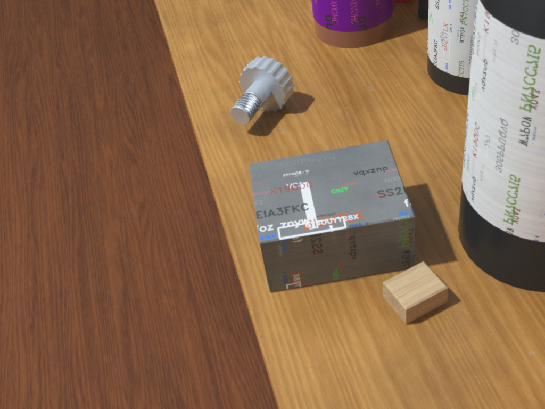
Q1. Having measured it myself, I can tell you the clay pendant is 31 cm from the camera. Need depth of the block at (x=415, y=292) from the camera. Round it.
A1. 38 cm

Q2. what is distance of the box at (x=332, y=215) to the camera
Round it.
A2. 39 cm

